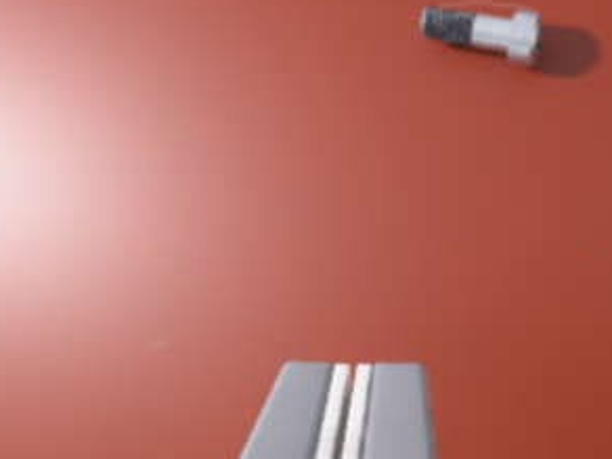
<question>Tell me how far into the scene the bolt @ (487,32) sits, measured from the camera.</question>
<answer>Roughly 0.197 m.</answer>
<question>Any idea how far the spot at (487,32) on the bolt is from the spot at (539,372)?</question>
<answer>Roughly 0.081 m.</answer>
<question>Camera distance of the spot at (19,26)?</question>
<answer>Roughly 0.251 m.</answer>
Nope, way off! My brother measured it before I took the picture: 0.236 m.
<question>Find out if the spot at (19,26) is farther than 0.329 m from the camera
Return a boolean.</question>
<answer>False</answer>
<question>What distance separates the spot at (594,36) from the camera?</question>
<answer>Roughly 0.187 m.</answer>
